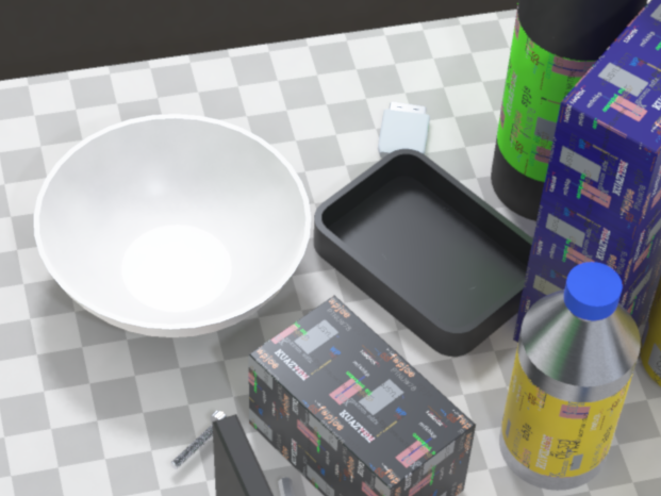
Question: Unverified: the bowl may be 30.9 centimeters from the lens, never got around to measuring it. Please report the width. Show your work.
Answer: Distance from the camera ≈ 110.6 cm
Edge pixels: (34, 225), (309, 225)
Apparent span = 309 − 34 = 275 px
Focal length ≈ 1790 px
Real span = distance from the camera × apparent span / focal length = 110.6 × 275 / 1790 = 17.0 cm
